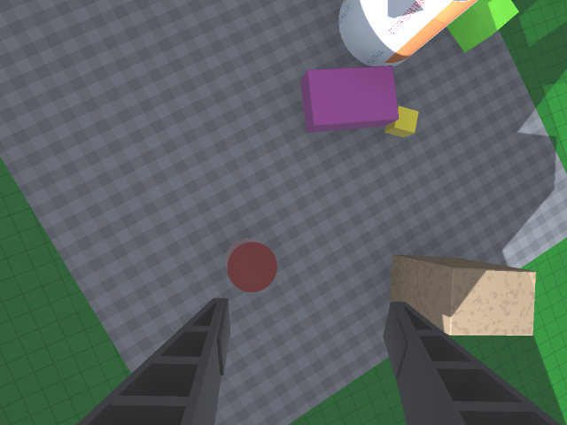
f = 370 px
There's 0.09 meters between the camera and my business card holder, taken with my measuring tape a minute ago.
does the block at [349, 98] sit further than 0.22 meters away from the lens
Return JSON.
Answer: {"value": true}
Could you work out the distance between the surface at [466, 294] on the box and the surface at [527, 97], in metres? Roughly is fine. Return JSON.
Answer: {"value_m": 0.23}
